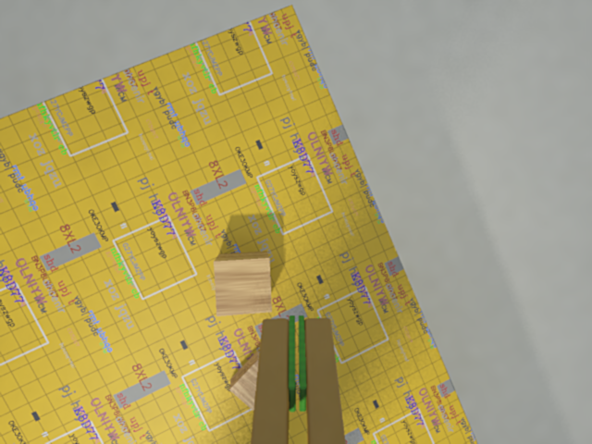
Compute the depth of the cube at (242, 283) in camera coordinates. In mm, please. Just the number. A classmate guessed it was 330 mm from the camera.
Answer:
327
